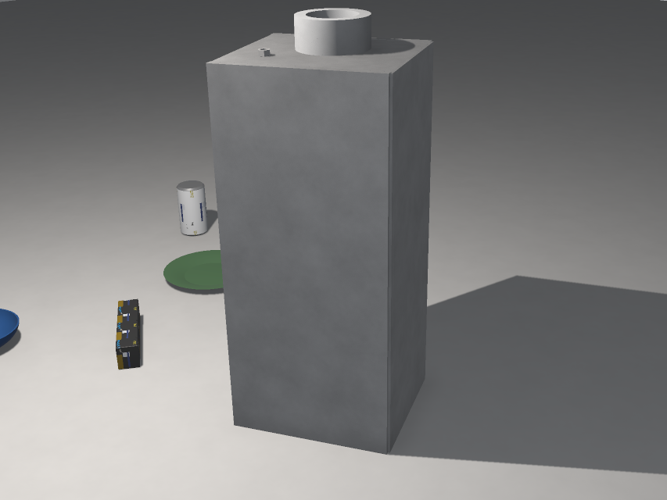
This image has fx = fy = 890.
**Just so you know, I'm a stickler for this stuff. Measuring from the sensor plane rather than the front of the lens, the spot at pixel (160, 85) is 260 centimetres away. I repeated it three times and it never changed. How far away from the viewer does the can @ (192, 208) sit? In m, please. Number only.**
1.52

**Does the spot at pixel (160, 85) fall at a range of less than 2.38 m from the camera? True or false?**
false

